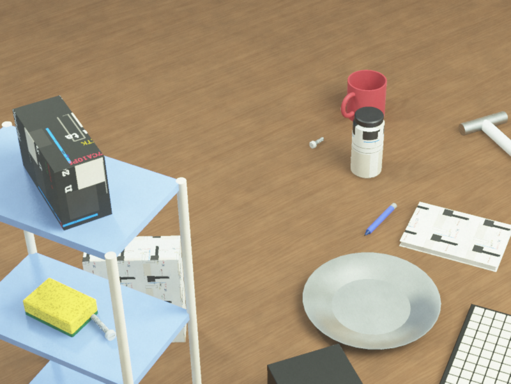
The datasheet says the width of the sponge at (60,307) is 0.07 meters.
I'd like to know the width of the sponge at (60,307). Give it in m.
0.07 meters.

